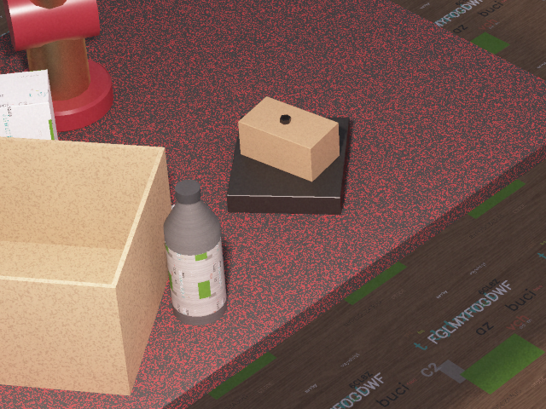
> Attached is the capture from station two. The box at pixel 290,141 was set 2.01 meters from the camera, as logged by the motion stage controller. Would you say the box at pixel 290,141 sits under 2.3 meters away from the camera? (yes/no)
Yes.
